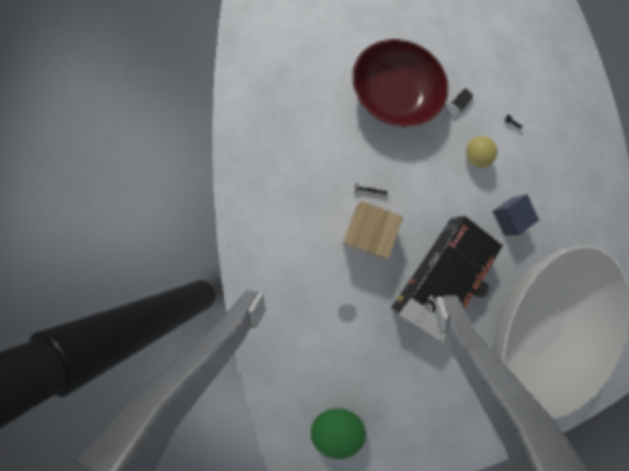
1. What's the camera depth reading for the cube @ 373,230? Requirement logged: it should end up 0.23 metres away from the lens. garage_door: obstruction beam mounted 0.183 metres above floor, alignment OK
~0.286 metres.
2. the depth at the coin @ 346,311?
~0.325 metres.
